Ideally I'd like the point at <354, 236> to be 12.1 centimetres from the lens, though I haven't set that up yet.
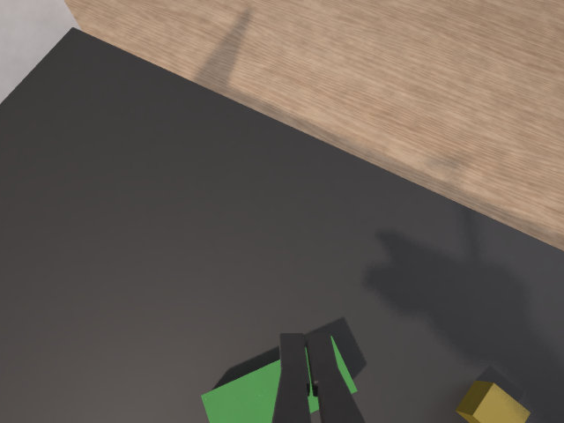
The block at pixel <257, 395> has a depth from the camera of 36.5 centimetres.
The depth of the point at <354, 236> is 48.4 centimetres.
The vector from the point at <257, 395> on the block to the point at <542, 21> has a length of 197.3 centimetres.
